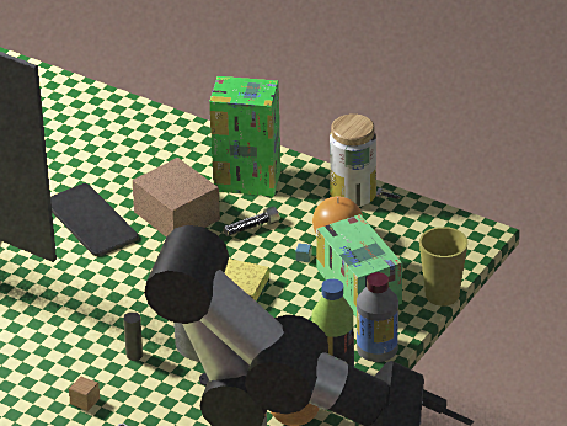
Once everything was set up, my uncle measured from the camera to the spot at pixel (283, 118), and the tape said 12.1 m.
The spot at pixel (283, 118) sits 12.1 m from the camera.
